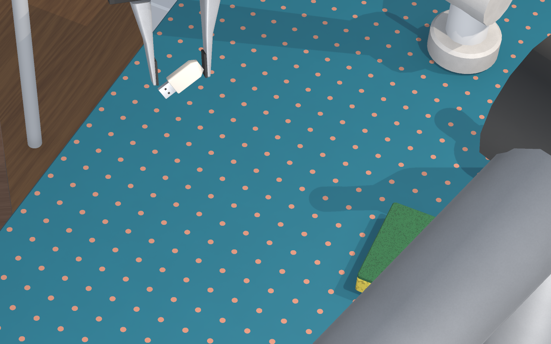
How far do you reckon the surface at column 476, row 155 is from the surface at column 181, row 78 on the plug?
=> 0.516 meters
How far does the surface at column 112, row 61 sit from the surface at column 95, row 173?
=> 1.331 meters
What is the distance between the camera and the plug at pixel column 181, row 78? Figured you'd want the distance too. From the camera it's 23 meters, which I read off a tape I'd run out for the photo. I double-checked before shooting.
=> 23 meters can't be right. It looks like about 1.311 meters.
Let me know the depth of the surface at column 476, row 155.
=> 1.708 meters
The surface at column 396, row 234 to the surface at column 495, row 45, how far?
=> 0.327 meters
